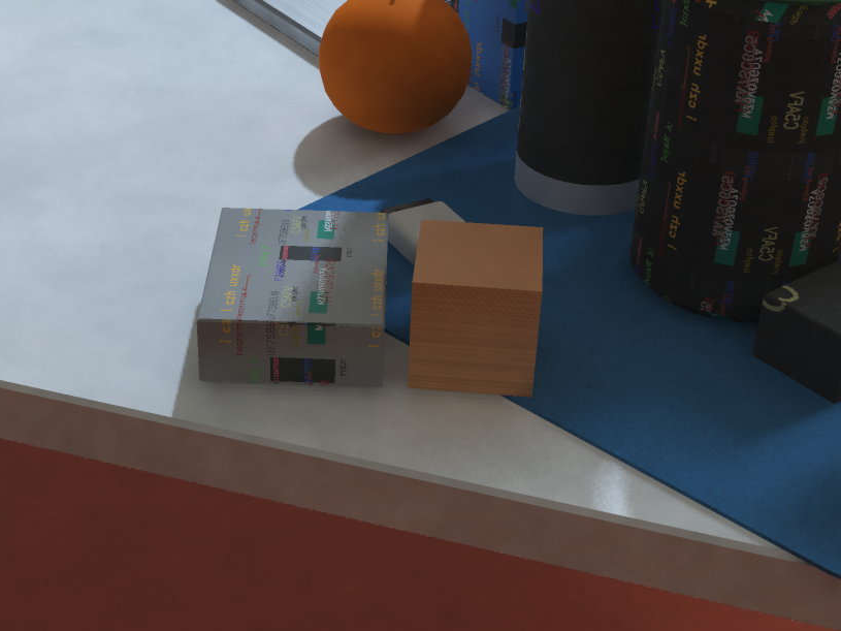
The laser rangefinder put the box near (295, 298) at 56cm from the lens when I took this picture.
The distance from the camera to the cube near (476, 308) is 54cm.
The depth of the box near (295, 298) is 56cm.
